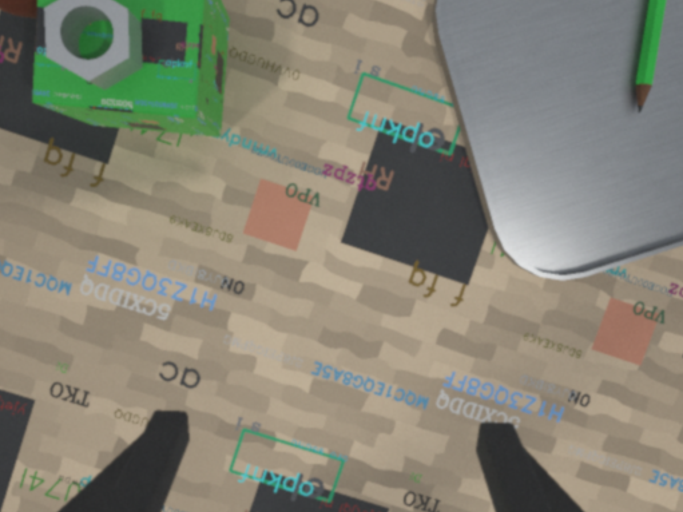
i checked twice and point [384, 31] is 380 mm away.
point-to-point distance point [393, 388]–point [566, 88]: 242 mm
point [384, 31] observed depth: 380 mm
